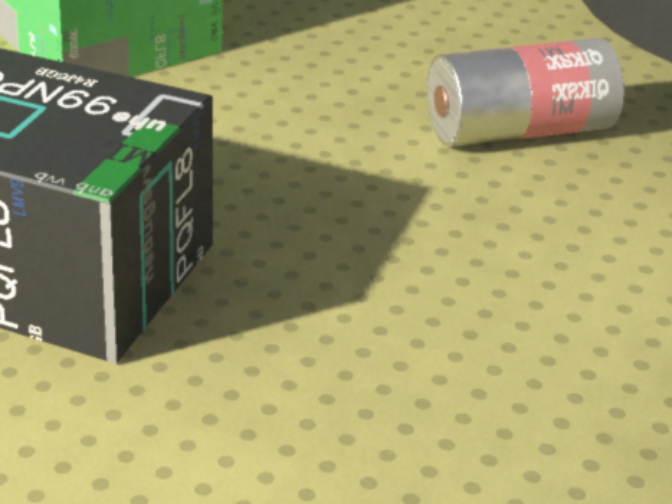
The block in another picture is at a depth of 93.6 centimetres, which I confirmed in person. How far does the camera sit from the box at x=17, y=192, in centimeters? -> around 37.6 centimetres
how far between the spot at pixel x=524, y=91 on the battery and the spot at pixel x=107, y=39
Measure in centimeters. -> around 15.6 centimetres
